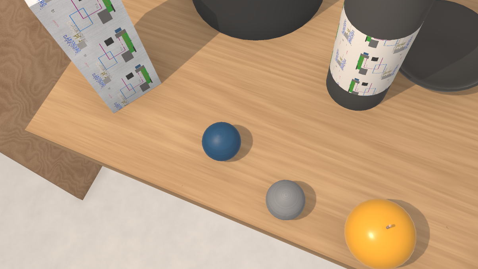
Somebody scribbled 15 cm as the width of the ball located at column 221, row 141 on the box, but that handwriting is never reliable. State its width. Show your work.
Distance from the camera ≈ 47.9 cm
Endpoints: (207, 155), (235, 127)
Span in the image = √((235 - 207)² + (155 - 127)²) = 40 px
Focal length ≈ 430 px
Real span = distance from the camera × span in the image / focal length = 47.9 × 40 / 430 = 4.5 cm
